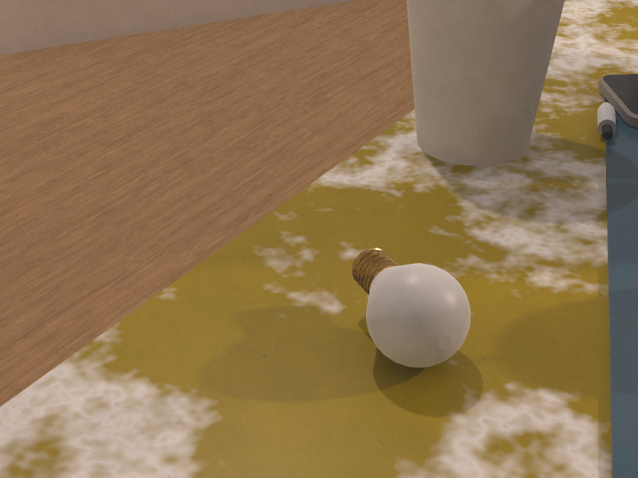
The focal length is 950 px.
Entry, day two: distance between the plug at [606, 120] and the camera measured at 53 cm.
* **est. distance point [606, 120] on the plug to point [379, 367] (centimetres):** 25
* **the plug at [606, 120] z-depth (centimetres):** 53
